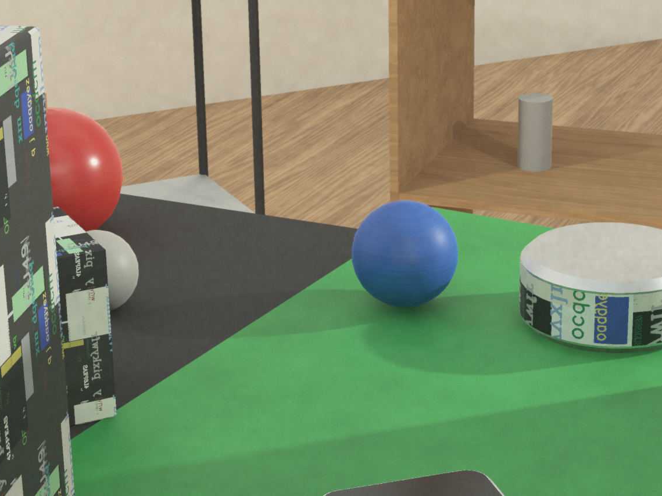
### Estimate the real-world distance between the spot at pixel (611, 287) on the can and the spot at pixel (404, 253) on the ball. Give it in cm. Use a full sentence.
The direct distance between the spot at pixel (611, 287) on the can and the spot at pixel (404, 253) on the ball works out to 10 cm.

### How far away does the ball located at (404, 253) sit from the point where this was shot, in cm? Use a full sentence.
The z-distance from the camera to the ball located at (404, 253) is 86.8 cm.

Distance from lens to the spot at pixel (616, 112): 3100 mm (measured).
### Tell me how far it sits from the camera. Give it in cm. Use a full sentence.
The depth at the spot at pixel (616, 112) is 310 cm.

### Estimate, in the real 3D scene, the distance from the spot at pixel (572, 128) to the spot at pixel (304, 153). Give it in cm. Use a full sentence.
The direct distance between the spot at pixel (572, 128) and the spot at pixel (304, 153) works out to 94.6 cm.

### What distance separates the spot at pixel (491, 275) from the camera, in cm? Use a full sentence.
The range from the camera to the spot at pixel (491, 275) is 87.2 cm.

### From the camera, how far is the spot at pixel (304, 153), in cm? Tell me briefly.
The spot at pixel (304, 153) sits 292.4 cm from the camera.

